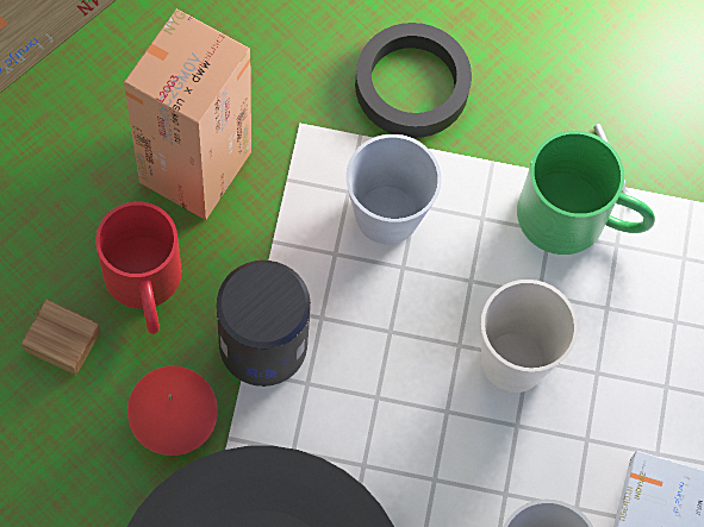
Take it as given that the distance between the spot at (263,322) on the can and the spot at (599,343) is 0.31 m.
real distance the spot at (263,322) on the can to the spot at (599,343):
0.31 m
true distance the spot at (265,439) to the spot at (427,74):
0.37 m
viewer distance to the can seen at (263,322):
1.45 m
